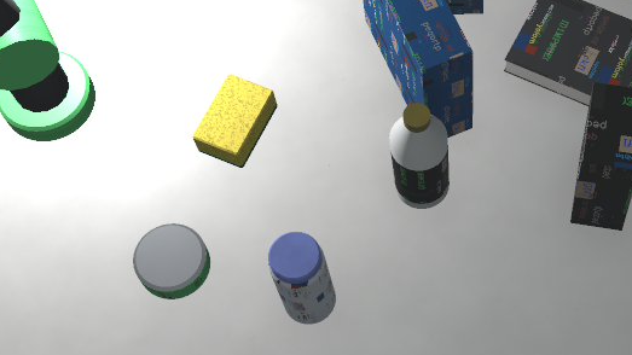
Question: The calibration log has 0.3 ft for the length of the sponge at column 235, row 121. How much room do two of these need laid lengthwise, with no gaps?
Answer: 0.6 ft

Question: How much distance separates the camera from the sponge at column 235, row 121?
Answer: 4.3 ft

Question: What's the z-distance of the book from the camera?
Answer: 4.4 ft

